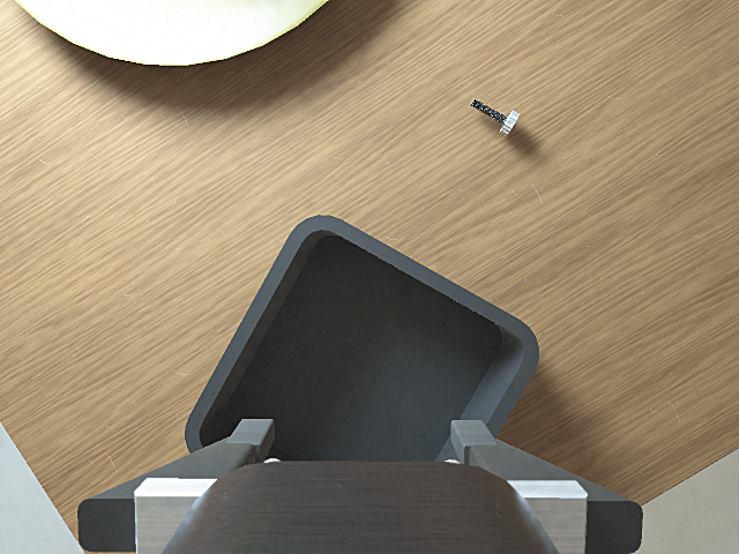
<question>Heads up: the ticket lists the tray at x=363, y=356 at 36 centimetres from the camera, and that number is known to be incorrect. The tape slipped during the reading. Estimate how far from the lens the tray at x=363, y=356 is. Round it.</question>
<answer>29 centimetres</answer>
